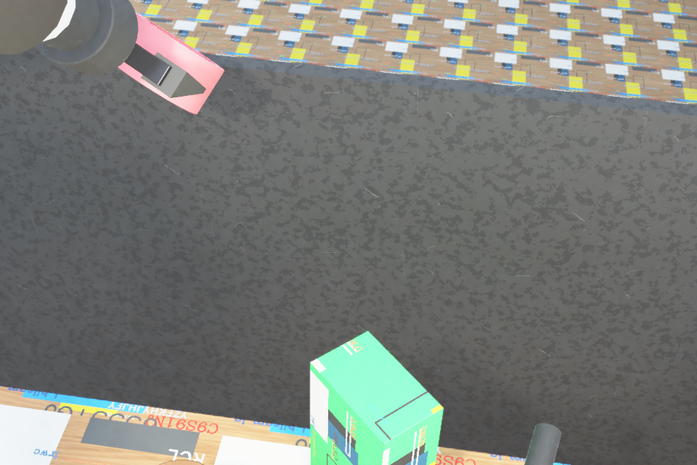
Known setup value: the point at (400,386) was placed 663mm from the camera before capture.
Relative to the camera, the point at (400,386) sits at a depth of 663mm.
